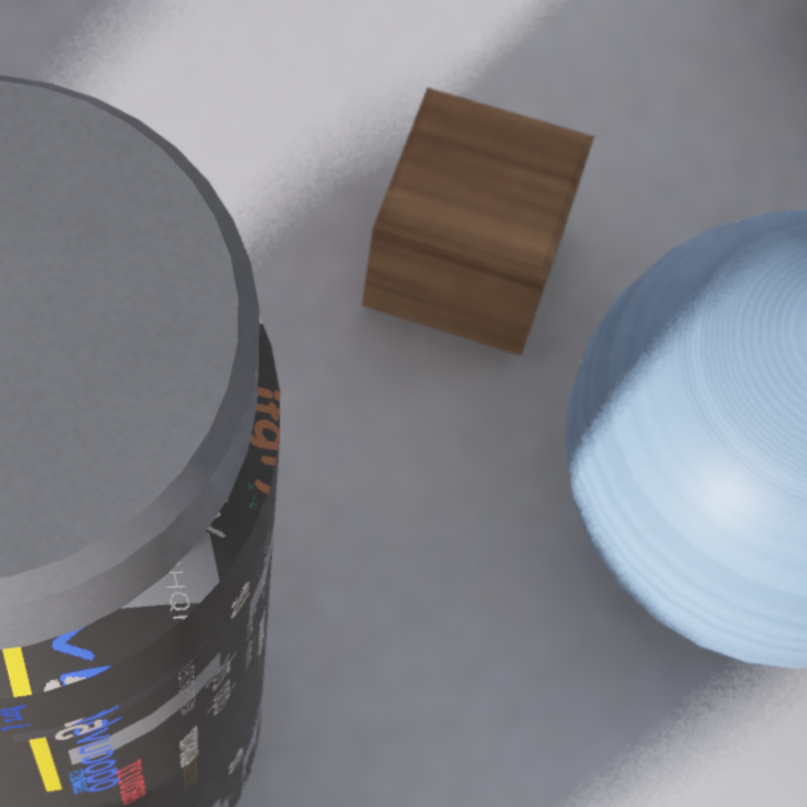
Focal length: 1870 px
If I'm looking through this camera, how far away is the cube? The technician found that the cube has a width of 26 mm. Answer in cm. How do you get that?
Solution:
Real size: about 2.6 cm, as given
Edge pixels: (387, 191), (558, 246)
Size in pixels = sqrt((558 - 387)^2 + (246 - 191)^2) = 180 px
Depth = focal length * real size / size in pixels = 1870 * 2.6 / 180 = 27.0 cm
